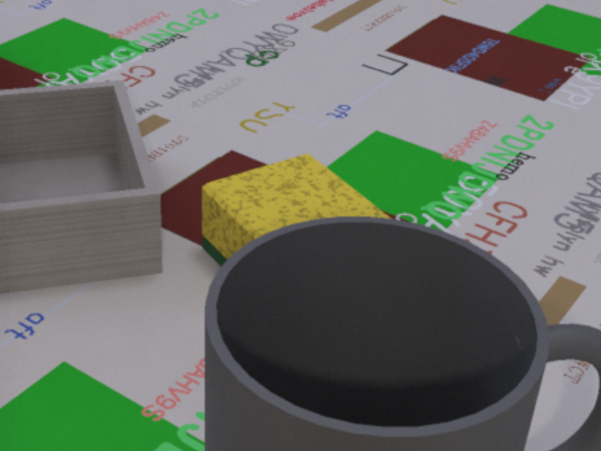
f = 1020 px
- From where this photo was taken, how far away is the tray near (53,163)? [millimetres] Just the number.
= 486
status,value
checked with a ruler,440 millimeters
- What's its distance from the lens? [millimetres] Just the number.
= 440
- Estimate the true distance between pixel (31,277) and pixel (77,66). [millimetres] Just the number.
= 188
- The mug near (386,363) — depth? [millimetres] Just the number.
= 299
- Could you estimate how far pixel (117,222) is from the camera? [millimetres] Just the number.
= 366
